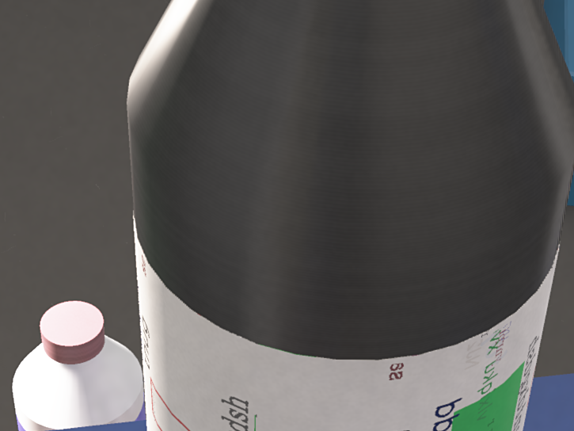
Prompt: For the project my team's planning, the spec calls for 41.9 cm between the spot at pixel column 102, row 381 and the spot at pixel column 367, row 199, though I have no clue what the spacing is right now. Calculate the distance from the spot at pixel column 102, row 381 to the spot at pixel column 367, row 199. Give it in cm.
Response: about 53.1 cm

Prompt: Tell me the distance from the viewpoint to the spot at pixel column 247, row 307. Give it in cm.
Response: about 20.5 cm

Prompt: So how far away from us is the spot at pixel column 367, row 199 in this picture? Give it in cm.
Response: about 19 cm

